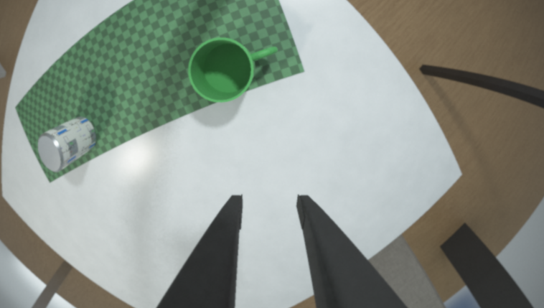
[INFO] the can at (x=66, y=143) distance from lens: 28 cm
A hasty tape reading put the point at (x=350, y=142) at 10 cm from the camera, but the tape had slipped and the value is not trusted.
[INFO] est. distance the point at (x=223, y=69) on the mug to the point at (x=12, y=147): 68 cm
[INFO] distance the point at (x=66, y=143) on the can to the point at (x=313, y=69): 43 cm
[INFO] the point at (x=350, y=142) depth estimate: 40 cm
